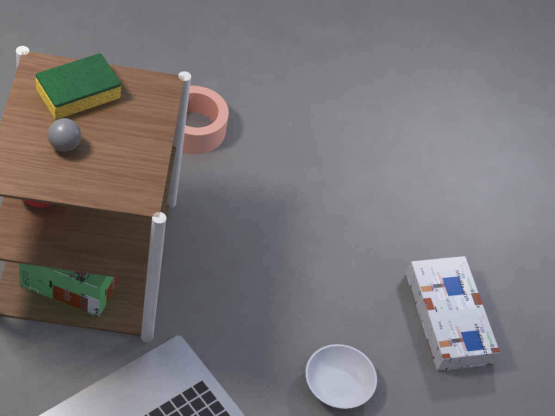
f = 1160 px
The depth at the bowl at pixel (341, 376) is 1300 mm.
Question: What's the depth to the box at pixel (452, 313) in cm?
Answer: Depth: 134 centimeters.

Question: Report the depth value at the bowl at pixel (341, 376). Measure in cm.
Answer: That's given as 130 centimeters.

